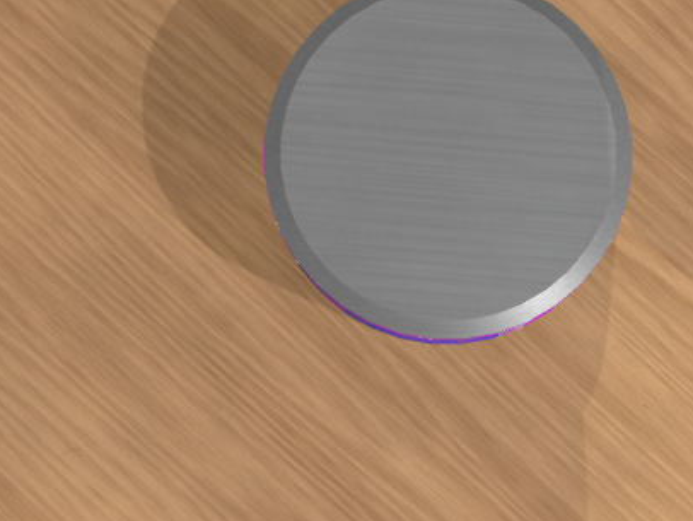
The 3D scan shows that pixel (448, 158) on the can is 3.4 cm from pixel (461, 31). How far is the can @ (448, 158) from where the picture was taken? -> 64.8 cm
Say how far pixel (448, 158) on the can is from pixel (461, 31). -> 3.4 cm
